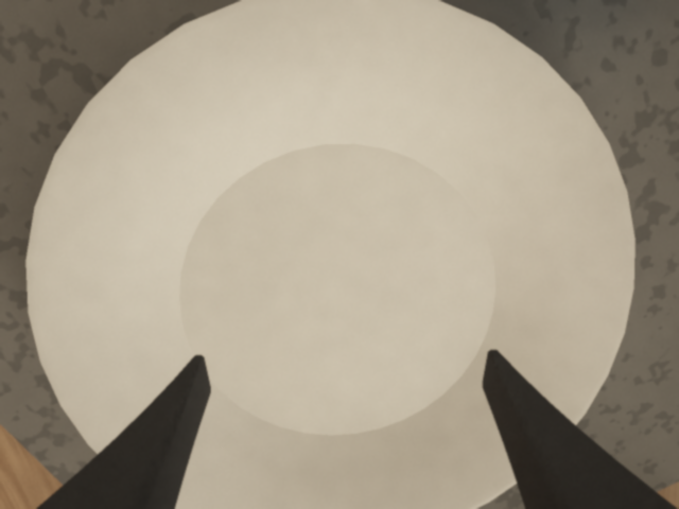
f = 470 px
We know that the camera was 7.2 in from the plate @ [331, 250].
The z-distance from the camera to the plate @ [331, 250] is 7.2 in.
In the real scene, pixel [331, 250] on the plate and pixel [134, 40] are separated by 4 in, point to point.
